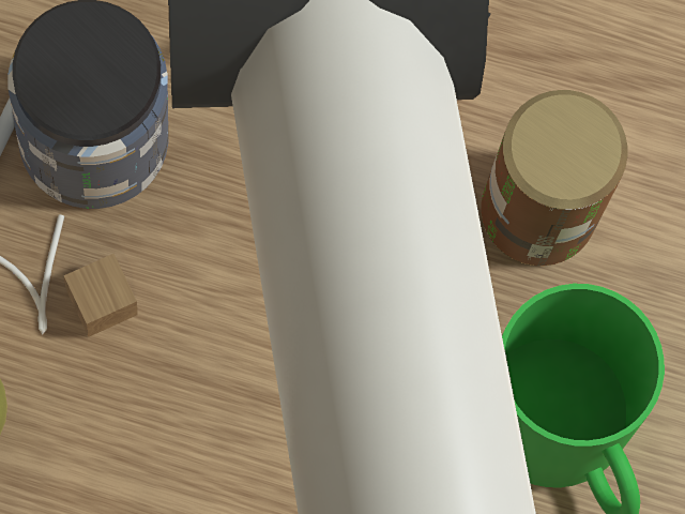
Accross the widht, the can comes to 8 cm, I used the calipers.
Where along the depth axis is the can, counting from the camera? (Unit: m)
1.83 metres
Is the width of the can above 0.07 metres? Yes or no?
yes
